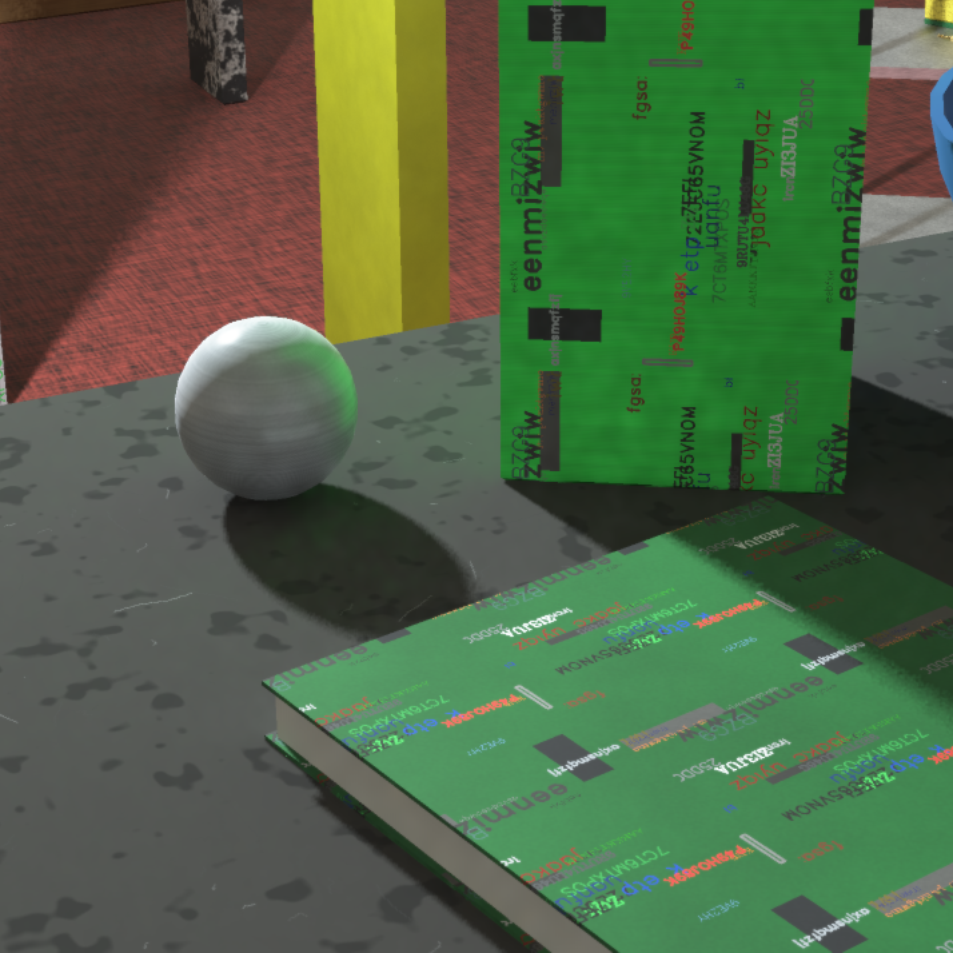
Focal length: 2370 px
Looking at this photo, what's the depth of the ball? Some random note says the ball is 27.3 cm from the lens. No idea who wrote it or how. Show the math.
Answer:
Physical size ≈ 3.9 cm
Opposite edges: (175, 408), (357, 408)
Size in the image = 357 − 175 = 182 px
Depth = focal length × physical size / size in the image = 2370 × 3.9 / 182 = 50.8 cm
